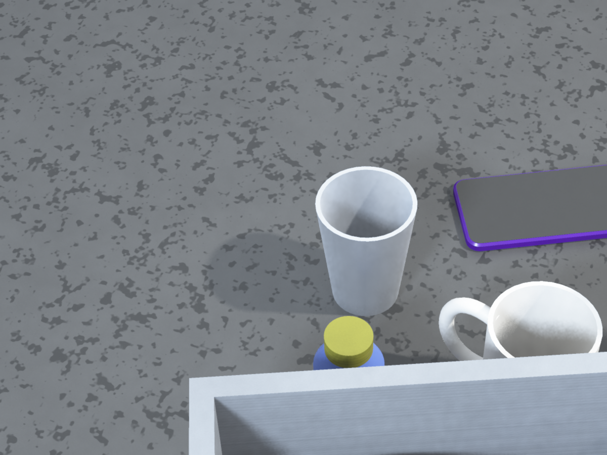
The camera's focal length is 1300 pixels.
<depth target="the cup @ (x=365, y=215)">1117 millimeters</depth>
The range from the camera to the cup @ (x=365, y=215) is 1117 millimeters.
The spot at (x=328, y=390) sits 896 millimeters from the camera.
